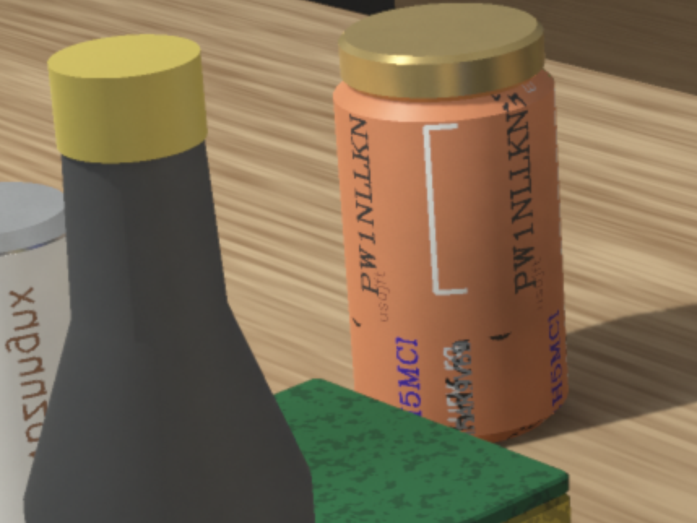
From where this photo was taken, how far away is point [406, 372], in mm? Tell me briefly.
About 913 millimetres.
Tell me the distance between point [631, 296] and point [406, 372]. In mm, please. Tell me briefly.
Roughly 155 millimetres in a straight line.
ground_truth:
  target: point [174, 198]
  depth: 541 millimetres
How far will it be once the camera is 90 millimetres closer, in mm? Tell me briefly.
Going by the figure you gave, it's 451 millimetres.
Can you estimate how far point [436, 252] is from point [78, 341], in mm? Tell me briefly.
349 millimetres
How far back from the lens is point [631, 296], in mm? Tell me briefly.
The depth is 1039 millimetres.
